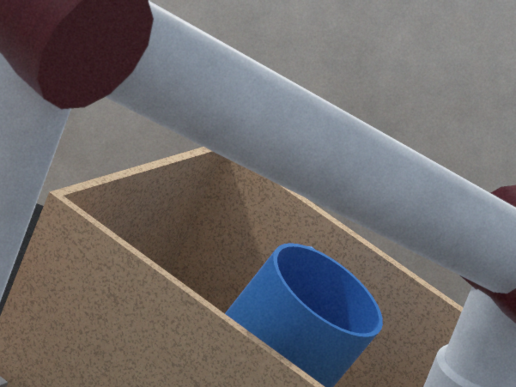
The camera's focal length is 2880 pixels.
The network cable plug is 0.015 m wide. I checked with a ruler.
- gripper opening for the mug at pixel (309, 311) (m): 0.08
